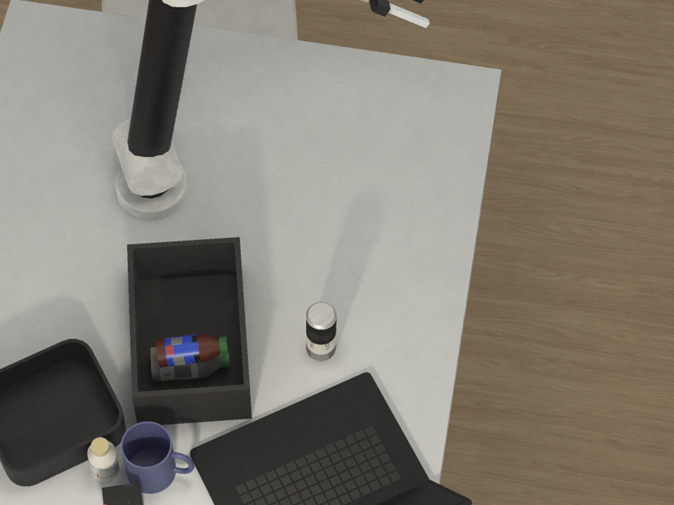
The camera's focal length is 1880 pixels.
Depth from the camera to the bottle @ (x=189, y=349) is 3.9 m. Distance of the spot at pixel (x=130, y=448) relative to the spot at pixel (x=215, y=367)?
0.25 m.
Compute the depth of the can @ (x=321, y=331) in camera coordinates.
3.92 m.
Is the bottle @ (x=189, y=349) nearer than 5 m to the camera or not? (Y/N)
Y.
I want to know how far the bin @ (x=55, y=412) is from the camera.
3.97 m.
